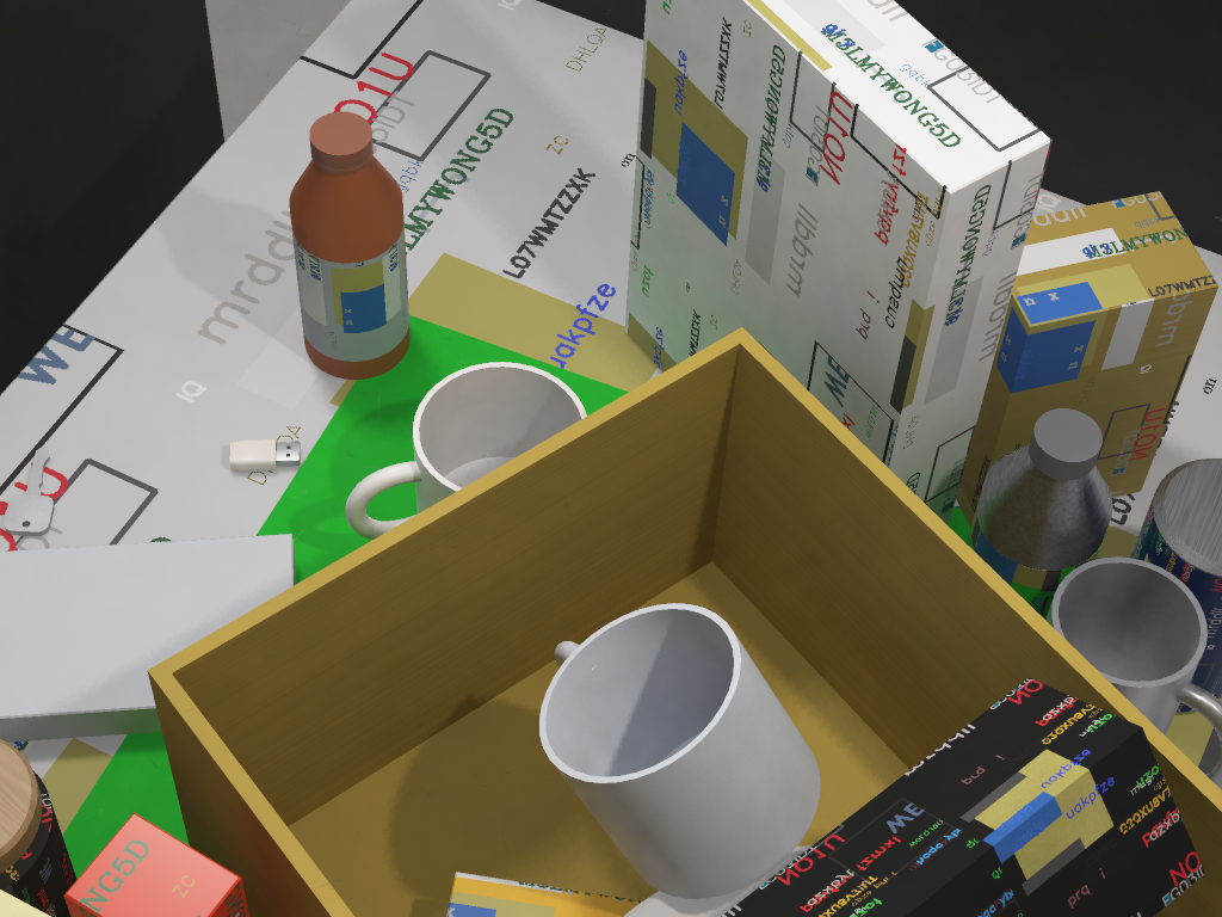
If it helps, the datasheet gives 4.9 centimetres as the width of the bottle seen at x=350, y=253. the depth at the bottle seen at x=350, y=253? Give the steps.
Actual span: about 4.9 cm, as given
Opposite edges: (294, 249), (404, 241)
Span in the image = sqrt((404 - 294)^2 + (249 - 241)^2) = 110 px
Focal length: about 2230 px
Depth = focal length * actual span / span in the image = 2230 * 4.9 / 110 = 99.3 cm
